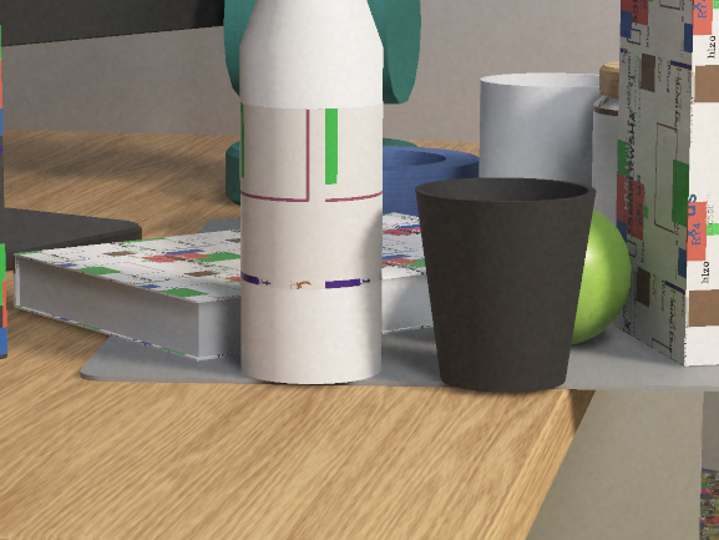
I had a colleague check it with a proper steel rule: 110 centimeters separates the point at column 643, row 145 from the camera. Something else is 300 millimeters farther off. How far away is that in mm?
1400 millimeters.
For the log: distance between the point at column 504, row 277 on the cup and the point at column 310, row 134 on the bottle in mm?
97 millimeters.
